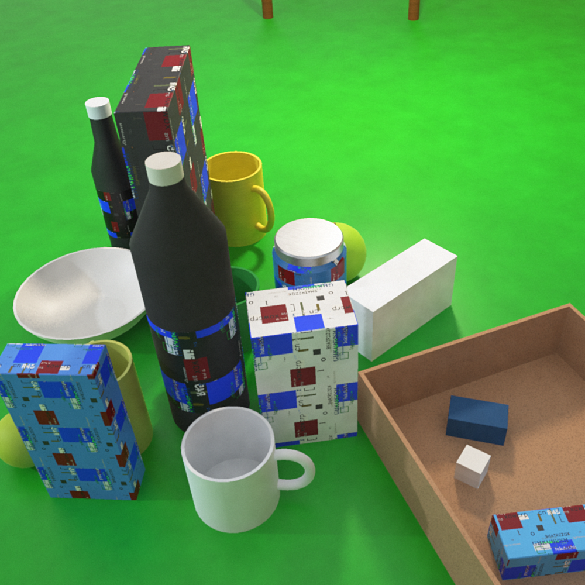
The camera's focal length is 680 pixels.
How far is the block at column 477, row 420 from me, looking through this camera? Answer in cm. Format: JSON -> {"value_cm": 69.1}
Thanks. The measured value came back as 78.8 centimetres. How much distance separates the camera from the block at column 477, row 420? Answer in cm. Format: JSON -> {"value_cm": 78.8}
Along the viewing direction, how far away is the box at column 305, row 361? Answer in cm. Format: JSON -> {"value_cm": 72.9}
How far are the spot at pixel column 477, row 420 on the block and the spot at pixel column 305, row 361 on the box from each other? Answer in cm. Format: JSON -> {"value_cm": 22.3}
